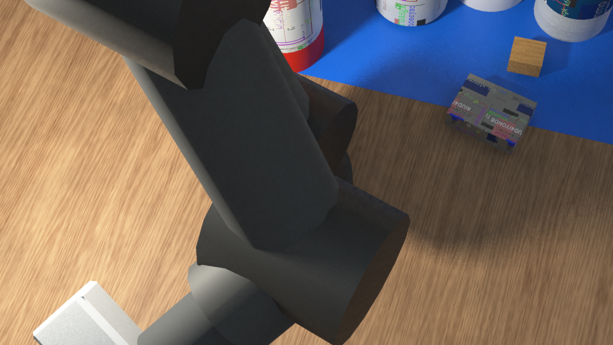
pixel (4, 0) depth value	99 centimetres
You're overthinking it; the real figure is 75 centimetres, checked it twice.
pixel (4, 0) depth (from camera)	75 centimetres
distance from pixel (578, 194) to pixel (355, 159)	16 centimetres
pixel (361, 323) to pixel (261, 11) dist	31 centimetres
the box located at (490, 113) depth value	65 centimetres
